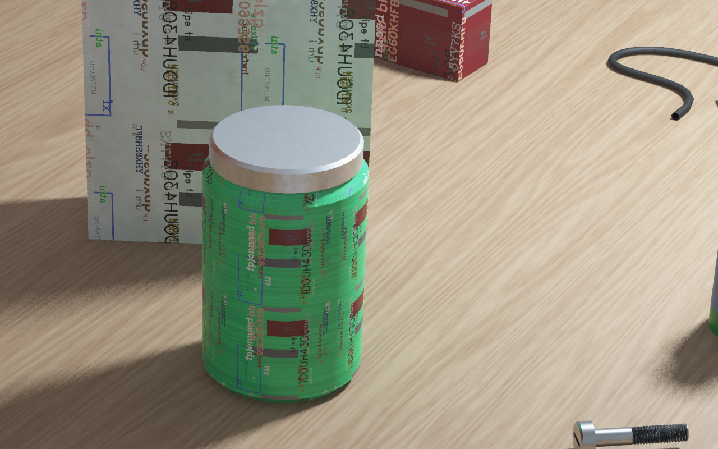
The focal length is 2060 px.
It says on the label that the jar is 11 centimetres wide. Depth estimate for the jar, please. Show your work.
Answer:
Physical size = 11.0 cm (given)
Endpoints: (202, 253), (365, 253)
Size in pixels = 365 − 202 = 163 px
Distance = focal length × physical size / size in pixels = 2060 × 11.0 / 163 = 139.0 cm
